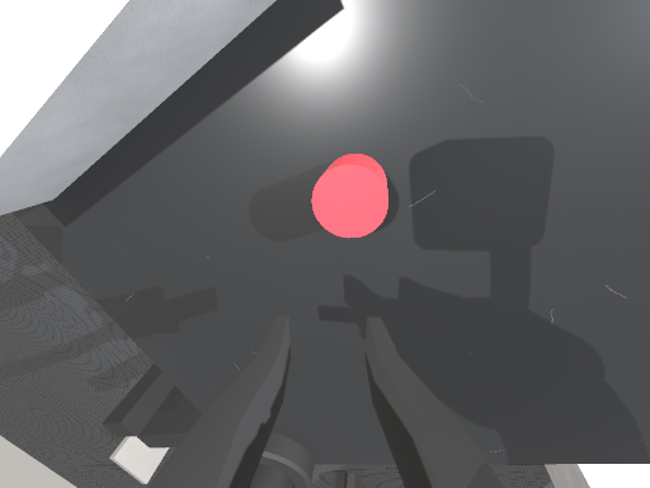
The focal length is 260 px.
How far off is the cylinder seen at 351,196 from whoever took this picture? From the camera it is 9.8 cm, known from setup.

9.8 cm

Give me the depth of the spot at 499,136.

10 cm

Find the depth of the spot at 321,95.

10.5 cm

